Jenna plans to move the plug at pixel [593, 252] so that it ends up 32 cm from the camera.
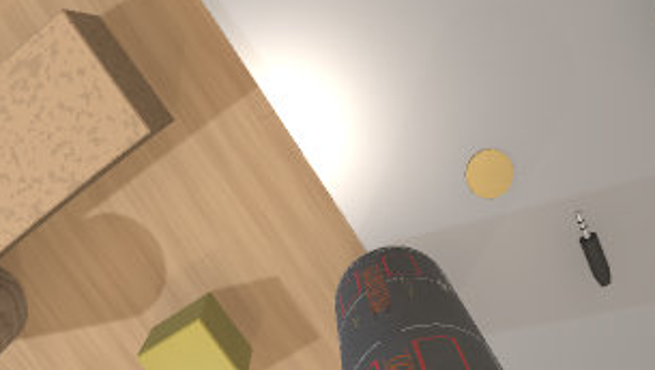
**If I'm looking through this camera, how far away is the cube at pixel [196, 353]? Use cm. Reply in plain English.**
26.7 cm or so.

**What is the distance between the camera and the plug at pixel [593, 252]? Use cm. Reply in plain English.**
The camera is 29.2 cm from the plug at pixel [593, 252].

